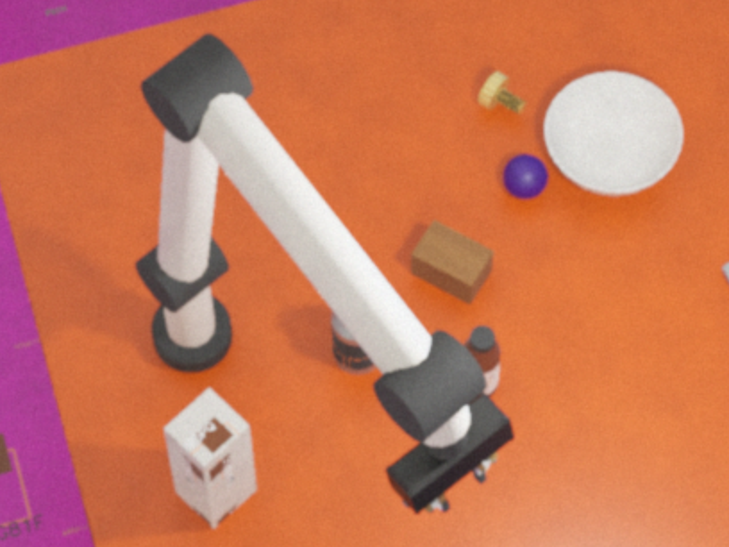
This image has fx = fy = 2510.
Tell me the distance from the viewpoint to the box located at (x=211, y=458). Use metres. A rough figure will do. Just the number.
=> 2.8
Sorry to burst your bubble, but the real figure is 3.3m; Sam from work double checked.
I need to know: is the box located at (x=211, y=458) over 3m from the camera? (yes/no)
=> Yes.
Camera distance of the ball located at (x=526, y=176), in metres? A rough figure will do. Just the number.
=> 3.7
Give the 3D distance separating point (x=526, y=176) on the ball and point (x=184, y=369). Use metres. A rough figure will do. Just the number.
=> 0.6
